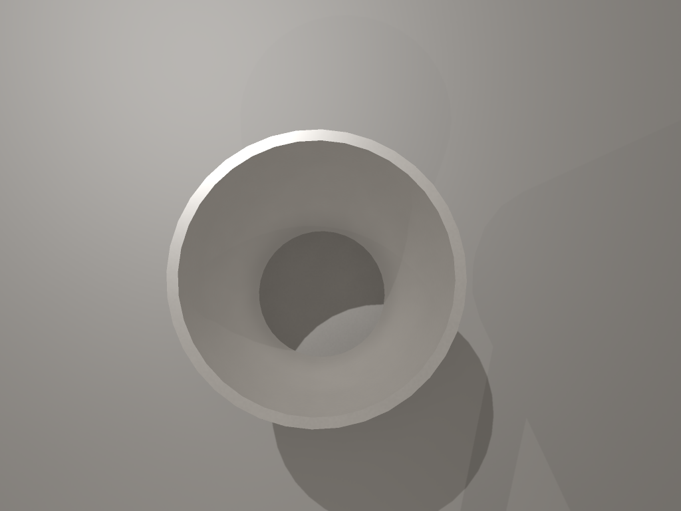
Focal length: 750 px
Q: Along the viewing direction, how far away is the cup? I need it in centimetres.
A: 29.3 centimetres
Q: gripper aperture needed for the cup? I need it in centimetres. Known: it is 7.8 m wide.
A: 7.8 m can't be right. It looks like about 7.8 centimetres.
